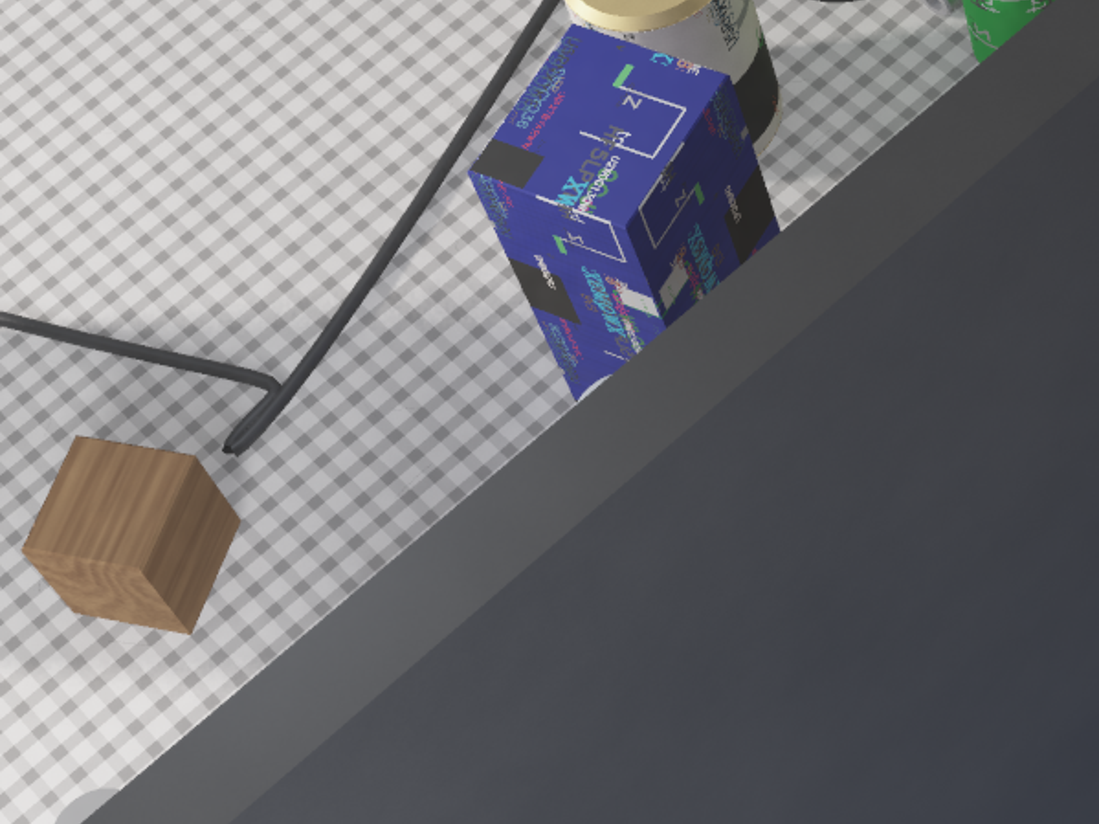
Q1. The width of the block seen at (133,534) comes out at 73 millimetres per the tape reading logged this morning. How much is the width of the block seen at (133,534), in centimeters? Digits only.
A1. 7.3

